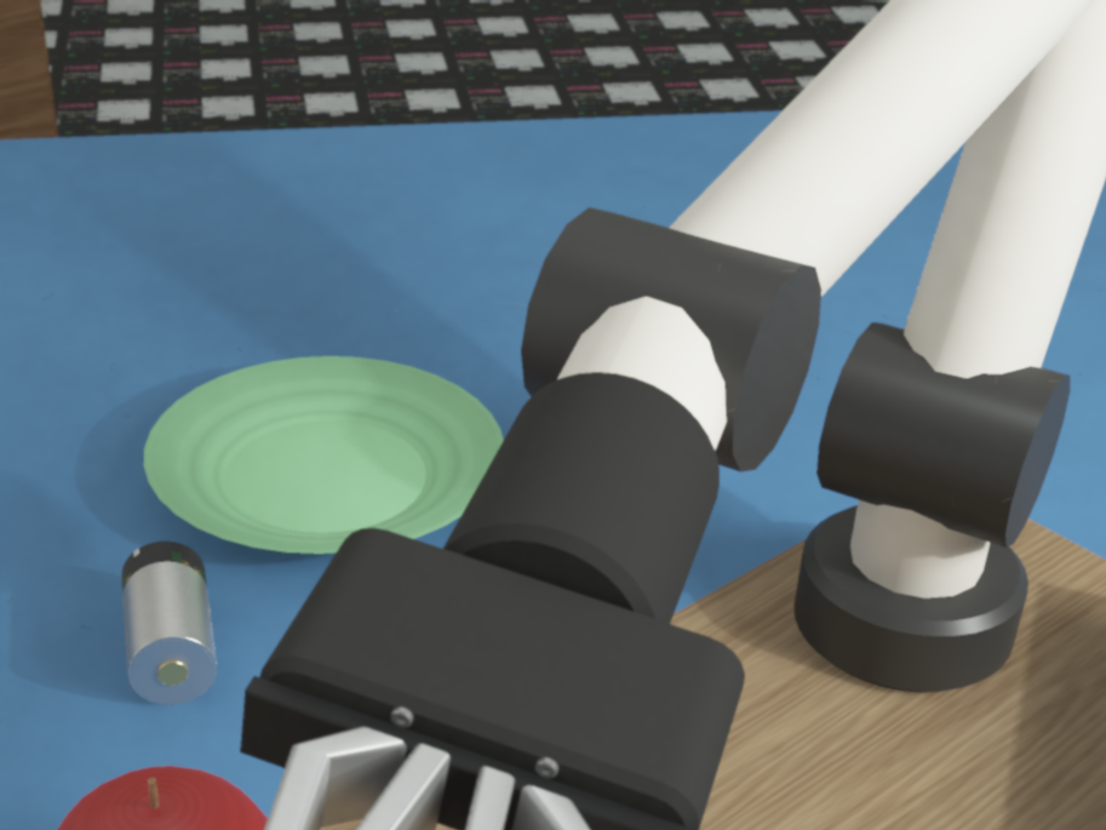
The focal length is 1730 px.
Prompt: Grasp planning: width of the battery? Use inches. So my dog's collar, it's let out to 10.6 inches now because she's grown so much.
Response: approx. 1.2 inches

